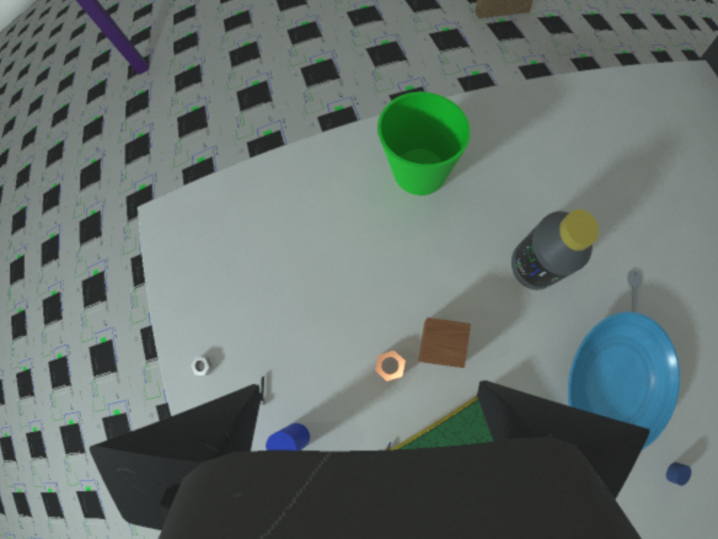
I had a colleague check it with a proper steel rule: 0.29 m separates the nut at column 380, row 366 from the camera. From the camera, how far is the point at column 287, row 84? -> roughly 1.306 m
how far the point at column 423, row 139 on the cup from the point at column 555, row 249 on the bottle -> roughly 0.155 m
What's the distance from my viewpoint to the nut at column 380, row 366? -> 0.29 m
